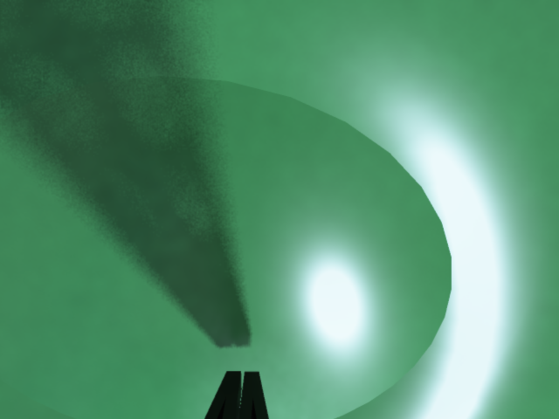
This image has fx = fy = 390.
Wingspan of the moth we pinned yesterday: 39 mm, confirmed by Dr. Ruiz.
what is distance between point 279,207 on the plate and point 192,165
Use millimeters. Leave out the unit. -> 23
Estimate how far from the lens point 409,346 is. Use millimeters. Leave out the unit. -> 129
